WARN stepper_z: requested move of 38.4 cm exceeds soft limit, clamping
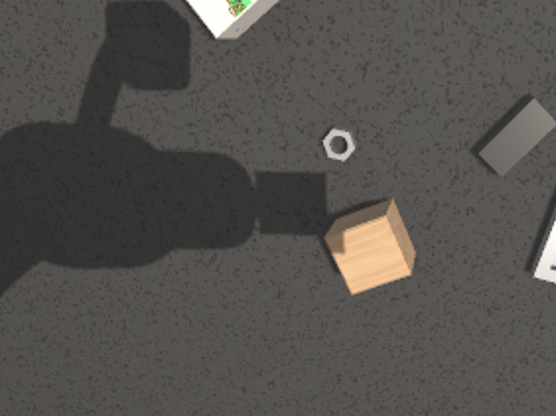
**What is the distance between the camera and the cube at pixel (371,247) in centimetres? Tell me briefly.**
The cube at pixel (371,247) sits 29 cm from the camera.

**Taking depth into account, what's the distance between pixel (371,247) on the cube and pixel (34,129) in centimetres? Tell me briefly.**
Between pixel (371,247) on the cube and pixel (34,129), the distance is 21.5 cm.

